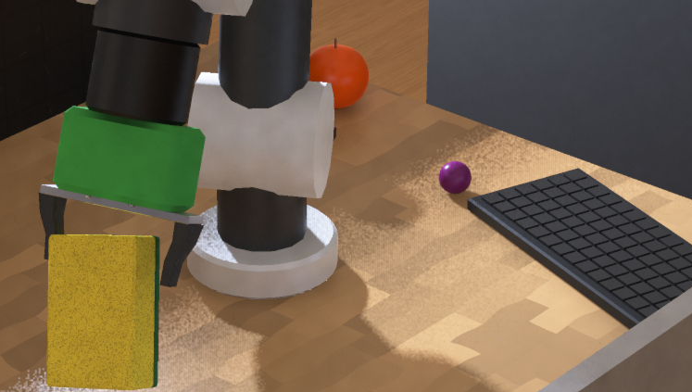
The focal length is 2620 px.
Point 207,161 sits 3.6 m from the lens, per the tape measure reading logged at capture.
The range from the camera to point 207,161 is 3.6 m.
